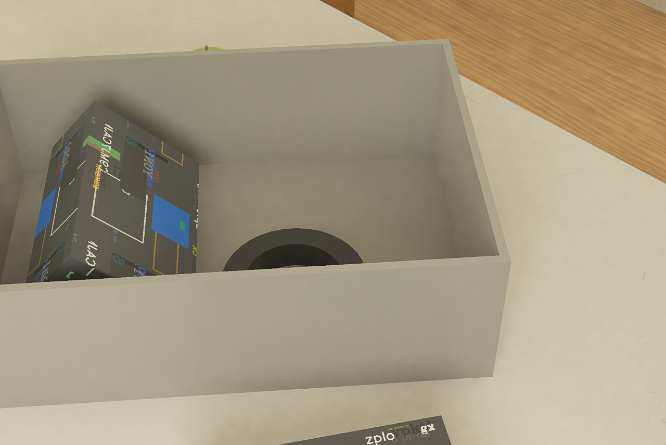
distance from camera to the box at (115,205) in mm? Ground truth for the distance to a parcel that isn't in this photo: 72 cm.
738 millimeters

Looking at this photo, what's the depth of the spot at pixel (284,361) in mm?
715 millimeters

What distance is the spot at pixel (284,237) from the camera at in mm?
813 millimeters

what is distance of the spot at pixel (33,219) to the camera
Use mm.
866 millimeters

